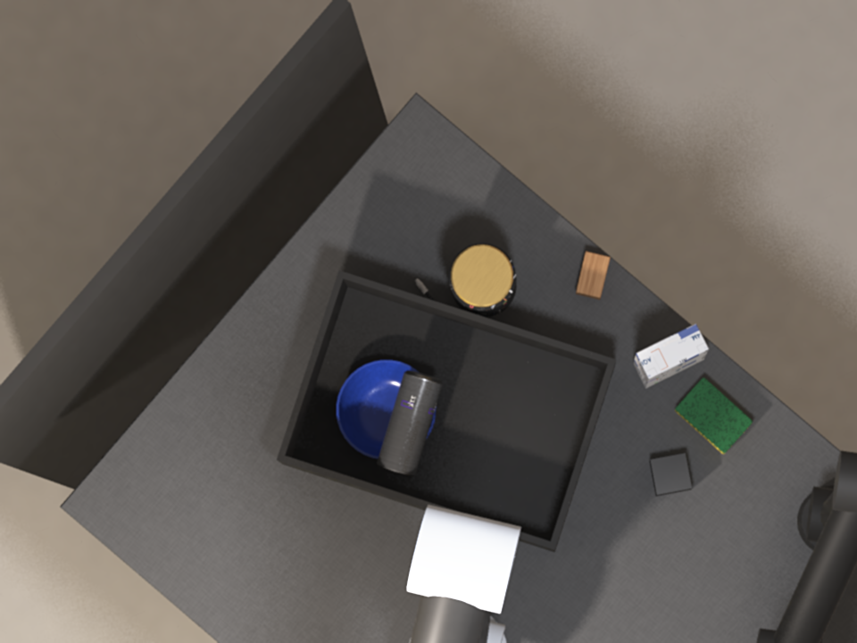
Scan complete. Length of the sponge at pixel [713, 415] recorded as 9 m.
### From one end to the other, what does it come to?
I think there's been a mix-up: it looks like 9 centimetres, not 9 m.

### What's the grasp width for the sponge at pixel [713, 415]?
6 centimetres

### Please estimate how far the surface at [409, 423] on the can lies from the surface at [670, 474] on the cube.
35 centimetres

